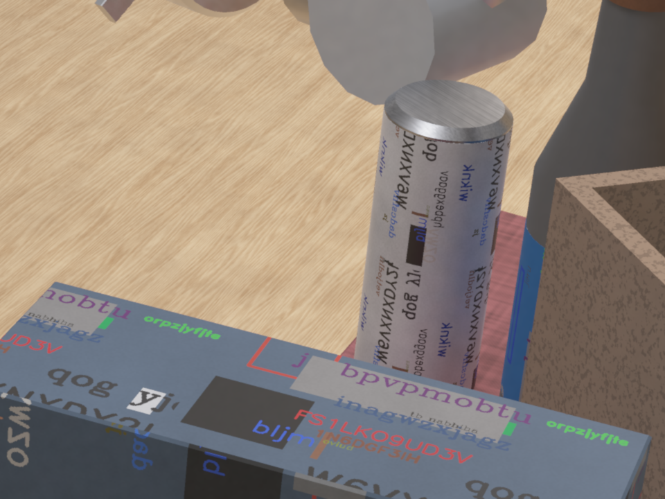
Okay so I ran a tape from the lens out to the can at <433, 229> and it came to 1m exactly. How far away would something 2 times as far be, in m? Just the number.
2
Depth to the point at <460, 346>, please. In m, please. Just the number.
1.032
